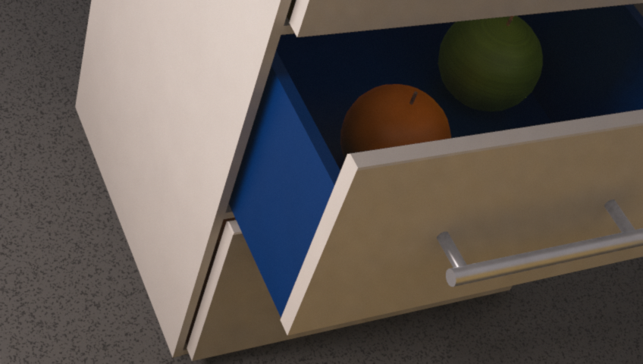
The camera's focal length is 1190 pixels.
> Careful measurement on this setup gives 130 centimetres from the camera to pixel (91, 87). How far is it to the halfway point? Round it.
65 centimetres
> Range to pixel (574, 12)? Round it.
around 115 centimetres
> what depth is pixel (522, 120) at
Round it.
around 120 centimetres
